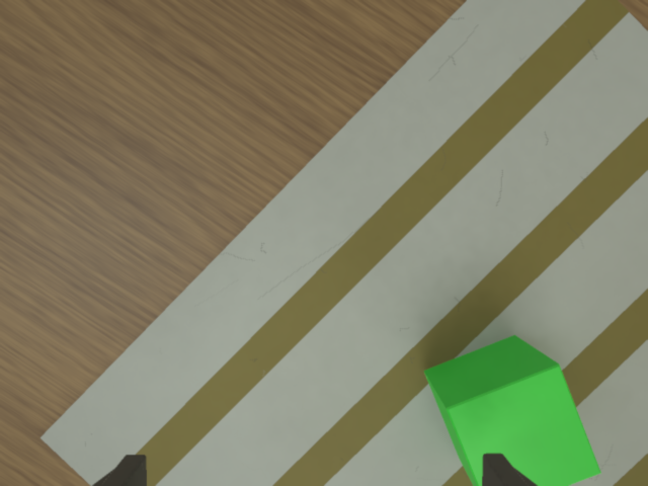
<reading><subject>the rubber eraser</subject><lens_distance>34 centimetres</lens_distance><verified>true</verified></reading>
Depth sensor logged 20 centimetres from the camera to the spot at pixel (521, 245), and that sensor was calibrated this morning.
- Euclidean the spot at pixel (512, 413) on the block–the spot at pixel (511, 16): 15 centimetres
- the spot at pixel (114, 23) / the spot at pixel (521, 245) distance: 19 centimetres
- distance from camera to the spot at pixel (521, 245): 20 centimetres
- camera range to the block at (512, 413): 16 centimetres
